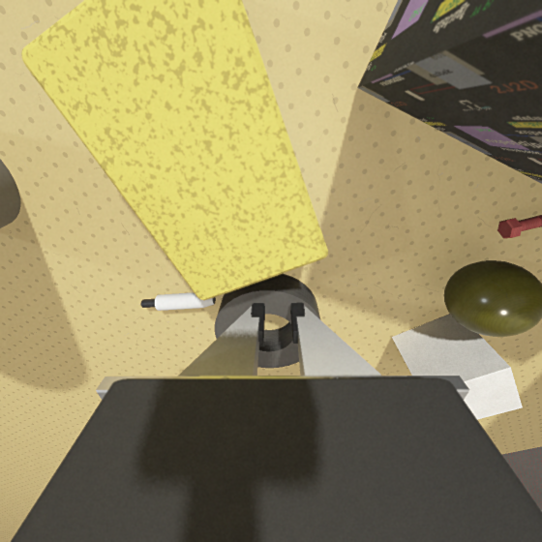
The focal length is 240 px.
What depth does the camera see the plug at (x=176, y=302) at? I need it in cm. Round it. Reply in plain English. Roughly 15 cm from the viewpoint.
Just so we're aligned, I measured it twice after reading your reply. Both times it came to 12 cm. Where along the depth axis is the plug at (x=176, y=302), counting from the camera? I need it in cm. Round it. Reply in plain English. 12 cm, as you mentioned.
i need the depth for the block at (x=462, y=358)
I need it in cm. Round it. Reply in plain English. That's 11 cm.
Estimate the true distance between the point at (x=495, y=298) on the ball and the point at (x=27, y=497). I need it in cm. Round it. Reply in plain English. 52 cm
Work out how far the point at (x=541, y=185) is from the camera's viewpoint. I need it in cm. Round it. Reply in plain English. 9 cm from the camera.
